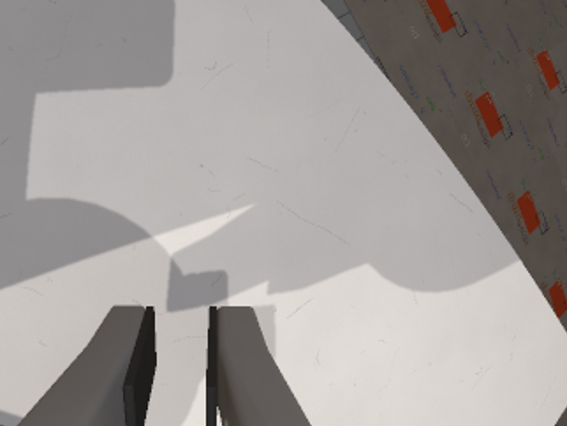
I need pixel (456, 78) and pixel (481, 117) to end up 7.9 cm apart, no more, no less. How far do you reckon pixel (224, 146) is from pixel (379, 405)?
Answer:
The distance from pixel (224, 146) to pixel (379, 405) is 11.4 cm.
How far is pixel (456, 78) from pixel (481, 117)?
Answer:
A string stretched from pixel (456, 78) to pixel (481, 117) would measure 10.9 cm.
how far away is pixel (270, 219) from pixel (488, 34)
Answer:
Pixel (488, 34) and pixel (270, 219) are 131 cm apart.
